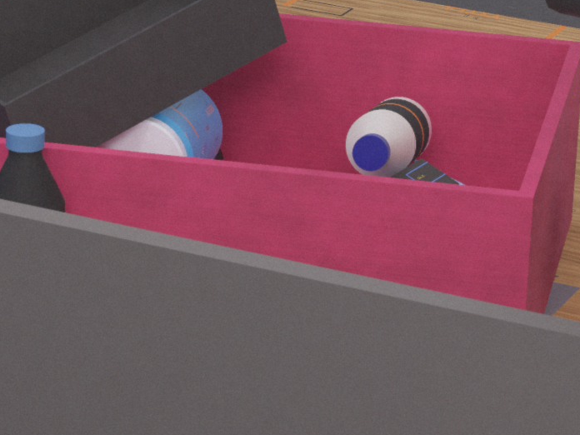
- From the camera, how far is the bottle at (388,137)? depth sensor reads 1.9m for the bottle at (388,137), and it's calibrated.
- 1.9m
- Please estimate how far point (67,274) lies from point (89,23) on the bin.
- ~0.61m
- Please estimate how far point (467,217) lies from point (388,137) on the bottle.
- ~0.15m
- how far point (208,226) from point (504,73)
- ~0.33m
